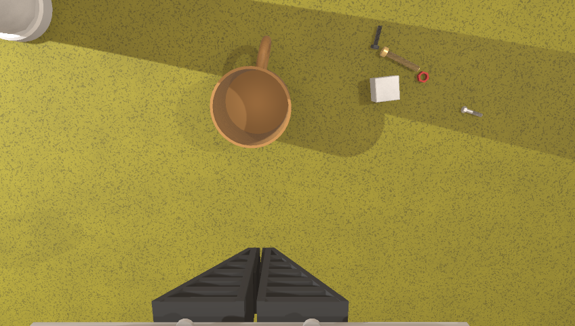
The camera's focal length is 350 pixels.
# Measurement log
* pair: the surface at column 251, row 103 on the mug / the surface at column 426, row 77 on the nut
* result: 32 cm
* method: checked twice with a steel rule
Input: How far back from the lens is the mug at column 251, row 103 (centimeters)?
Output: 65.3
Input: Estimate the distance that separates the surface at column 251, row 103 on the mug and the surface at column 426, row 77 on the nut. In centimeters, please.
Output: 32
